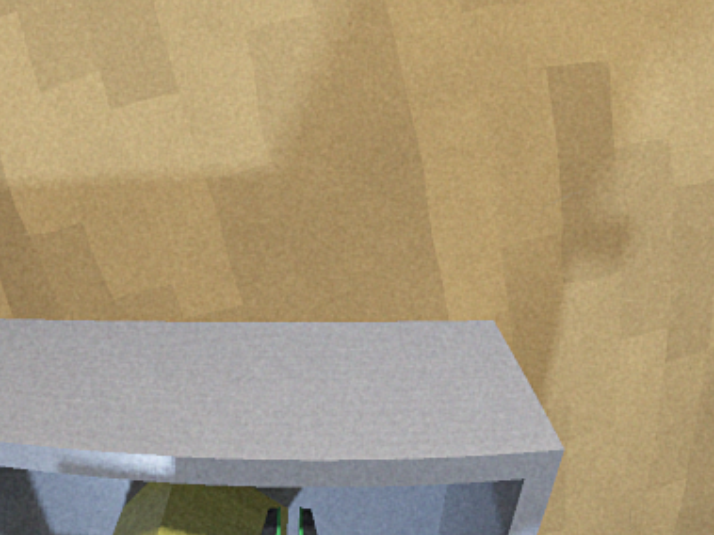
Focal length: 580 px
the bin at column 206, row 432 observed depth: 4.2 inches
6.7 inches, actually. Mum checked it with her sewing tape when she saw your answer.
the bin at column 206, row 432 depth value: 6.7 inches
